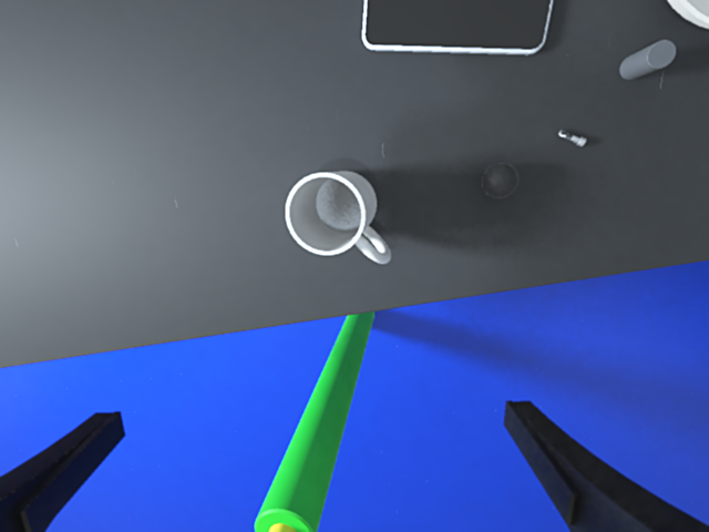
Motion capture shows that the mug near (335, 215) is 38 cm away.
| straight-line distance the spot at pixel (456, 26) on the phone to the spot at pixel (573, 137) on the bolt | 15 cm. |
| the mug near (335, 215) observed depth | 38 cm. |
